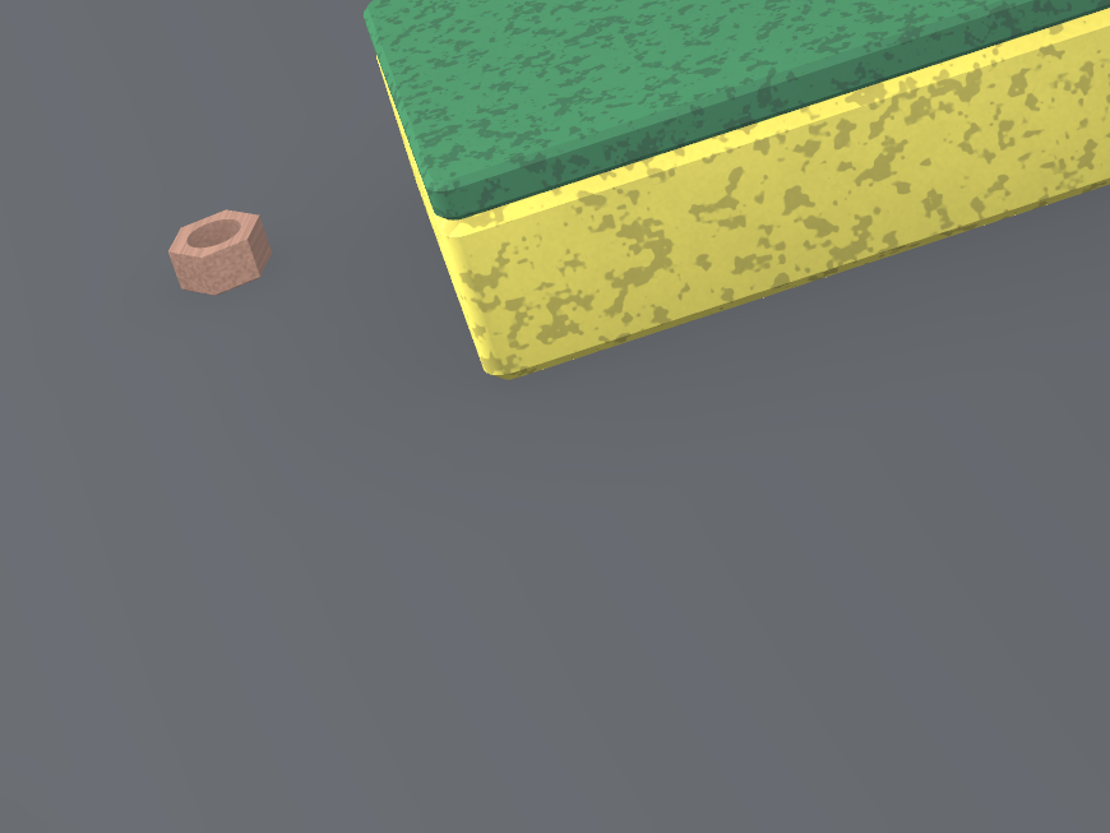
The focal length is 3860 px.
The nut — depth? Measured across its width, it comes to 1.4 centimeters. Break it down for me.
True size = 1.4 cm (given)
Opposite edges: (175, 270), (265, 234)
Size in pixels = √((265 − 175)² + (270 − 234)²) = 97 px
Depth = focal length × true size ÷ size in pixels = 3860 × 1.4 ÷ 97 = 55.7 cm
